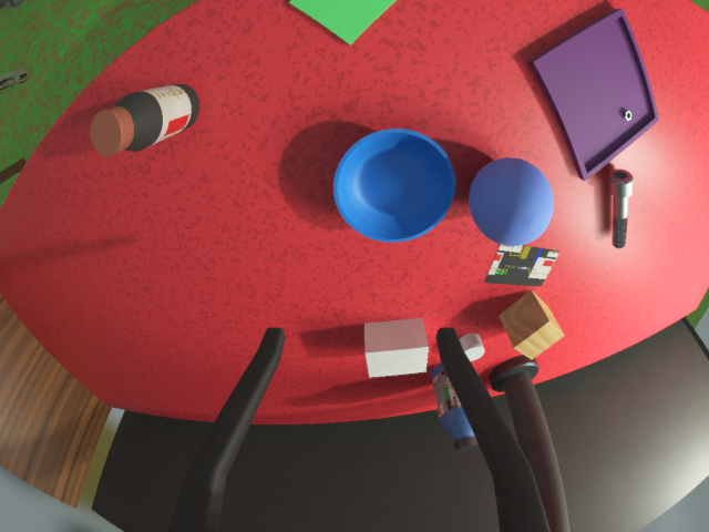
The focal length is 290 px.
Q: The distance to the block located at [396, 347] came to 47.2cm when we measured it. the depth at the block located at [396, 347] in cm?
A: 47.2cm
